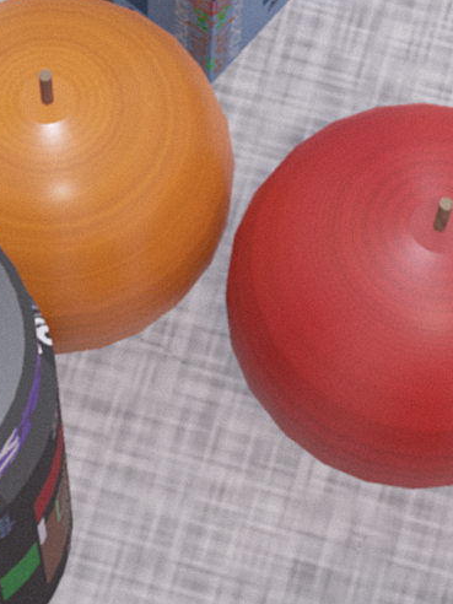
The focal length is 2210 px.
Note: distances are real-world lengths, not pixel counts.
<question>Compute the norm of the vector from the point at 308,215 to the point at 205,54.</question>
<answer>7.9 cm</answer>
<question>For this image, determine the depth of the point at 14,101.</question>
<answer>41.6 cm</answer>
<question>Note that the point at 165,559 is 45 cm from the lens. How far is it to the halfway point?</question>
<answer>22.5 cm</answer>
